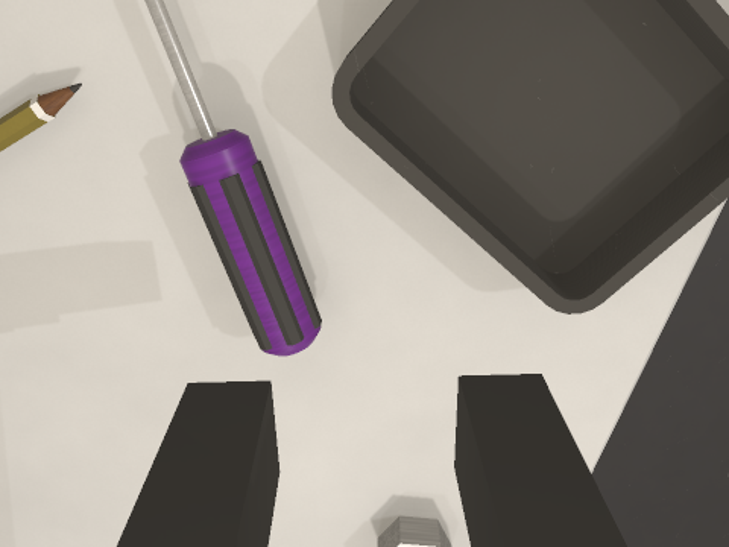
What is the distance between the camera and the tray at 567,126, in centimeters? approximately 17.7 centimetres
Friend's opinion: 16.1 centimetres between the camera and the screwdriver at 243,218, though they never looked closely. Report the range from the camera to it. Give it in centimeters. approximately 17.1 centimetres
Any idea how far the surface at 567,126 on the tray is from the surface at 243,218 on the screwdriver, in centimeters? approximately 9.4 centimetres
